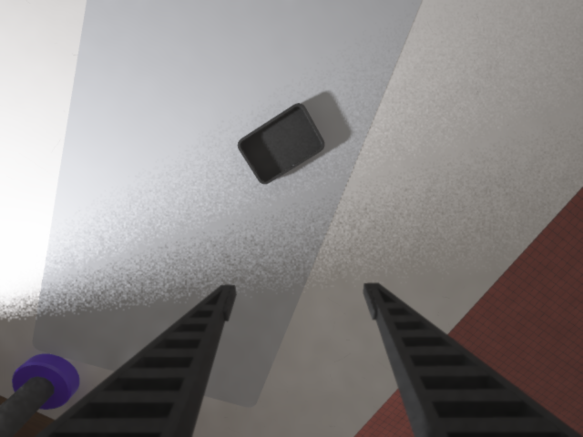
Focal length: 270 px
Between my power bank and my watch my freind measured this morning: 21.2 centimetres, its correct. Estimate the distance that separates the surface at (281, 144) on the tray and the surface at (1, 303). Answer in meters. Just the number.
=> 0.481
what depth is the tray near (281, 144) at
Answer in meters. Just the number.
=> 0.358
